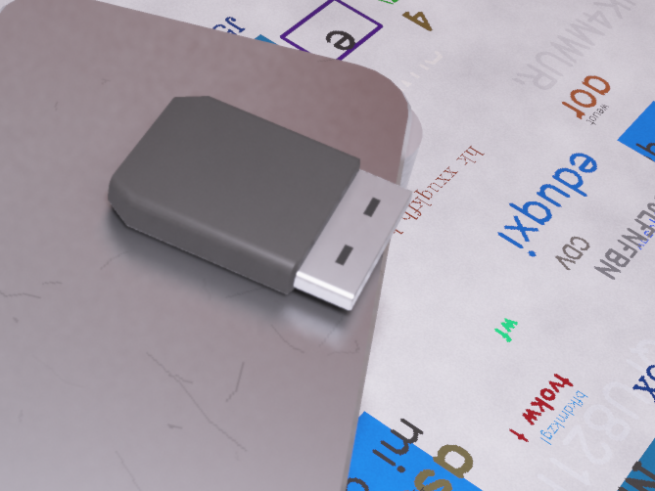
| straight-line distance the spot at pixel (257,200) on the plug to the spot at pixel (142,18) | 6.7 centimetres |
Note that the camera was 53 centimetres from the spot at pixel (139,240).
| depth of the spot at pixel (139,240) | 53 centimetres |
